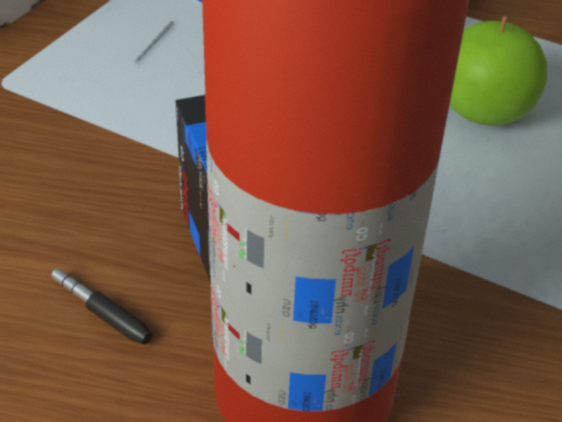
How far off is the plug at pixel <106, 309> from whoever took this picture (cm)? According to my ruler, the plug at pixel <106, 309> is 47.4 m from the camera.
About 47.4 centimeters, going by the photo. Is 47.4 m a typo?
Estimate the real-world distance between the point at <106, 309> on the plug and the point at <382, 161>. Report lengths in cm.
21.7 centimeters
